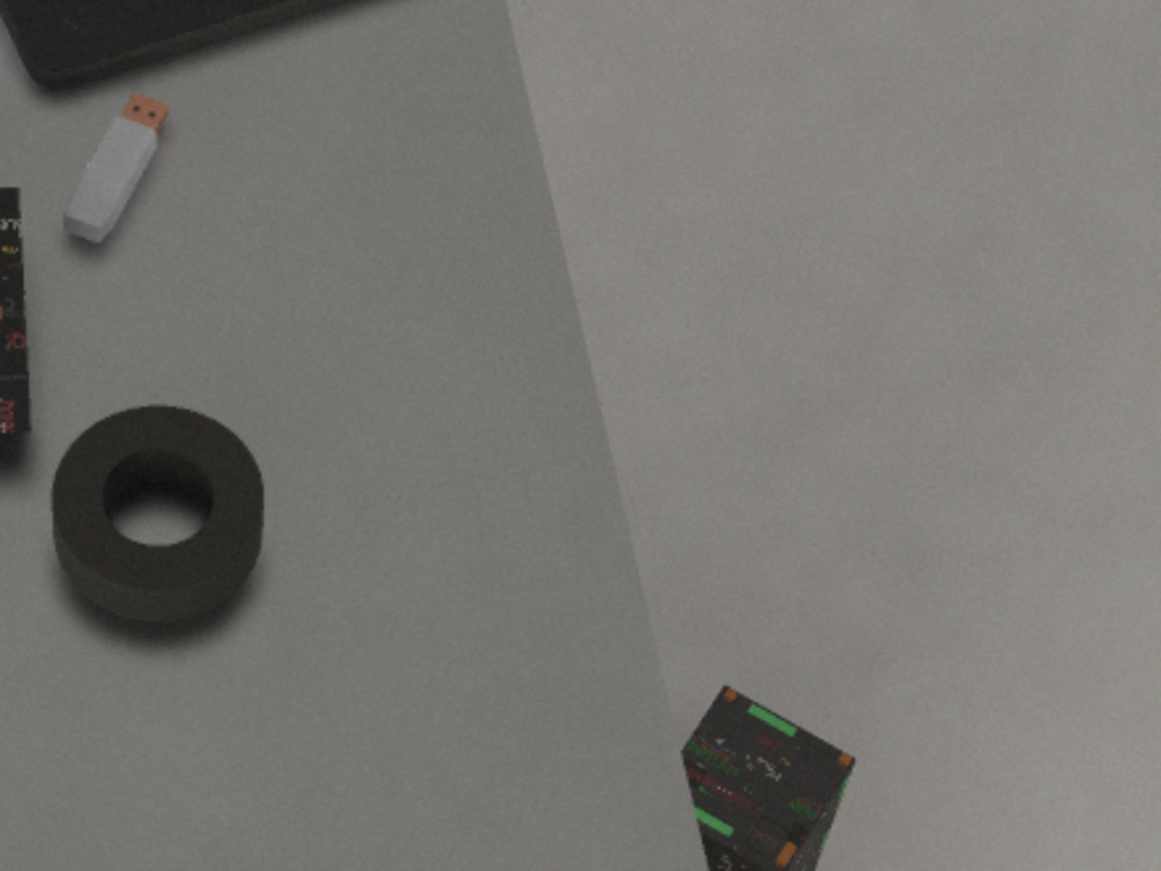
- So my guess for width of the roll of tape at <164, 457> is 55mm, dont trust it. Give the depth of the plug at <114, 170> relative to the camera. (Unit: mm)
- Roughly 1149 mm.
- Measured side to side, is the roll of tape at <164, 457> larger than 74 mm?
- no
